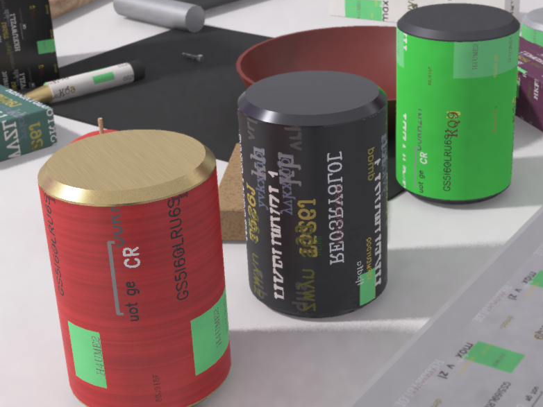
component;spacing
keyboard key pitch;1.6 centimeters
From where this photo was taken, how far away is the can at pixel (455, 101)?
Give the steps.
True size ≈ 12.6 cm
Edge pixels: (457, 204), (458, 3)
Size in pixels = √((458 − 457)² + (204 − 3)²) = 201 px
Focal length ≈ 1010 px
Distance from the camera = focal length × true size ÷ size in pixels = 1010 × 12.6 ÷ 201 = 63.3 cm
